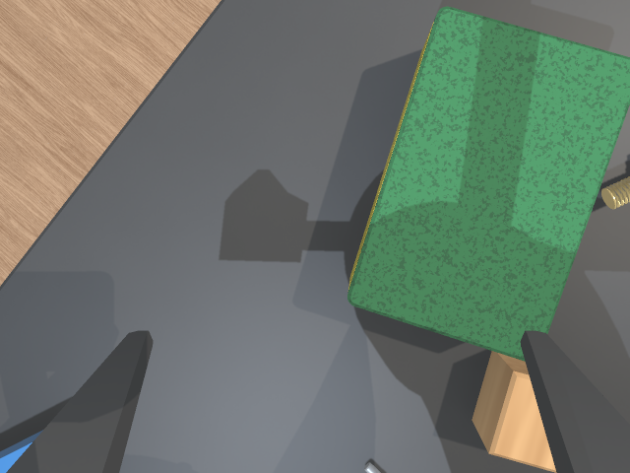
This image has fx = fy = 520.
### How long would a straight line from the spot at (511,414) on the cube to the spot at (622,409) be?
5.5 centimetres

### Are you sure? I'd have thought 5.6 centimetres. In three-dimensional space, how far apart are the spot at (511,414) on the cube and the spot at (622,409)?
5.5 centimetres

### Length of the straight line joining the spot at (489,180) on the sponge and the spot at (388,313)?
4.7 centimetres

